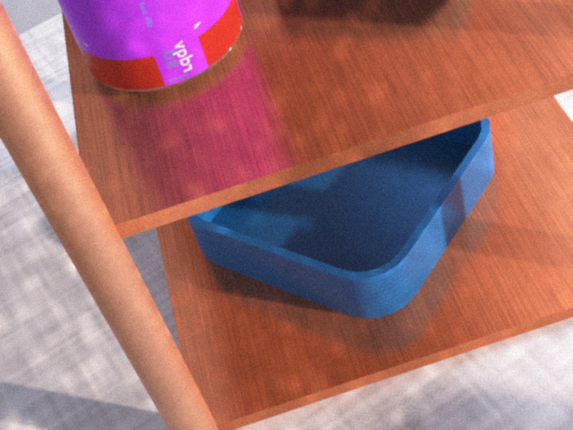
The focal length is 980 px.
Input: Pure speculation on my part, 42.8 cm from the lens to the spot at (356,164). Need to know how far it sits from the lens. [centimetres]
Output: It's about 58.1 cm away.
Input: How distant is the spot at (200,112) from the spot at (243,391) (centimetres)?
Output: My estimate is 15.3 cm.
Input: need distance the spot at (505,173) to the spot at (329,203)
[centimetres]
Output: ~10 cm
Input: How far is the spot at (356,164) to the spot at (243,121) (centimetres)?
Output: Somewhere around 18.7 cm.
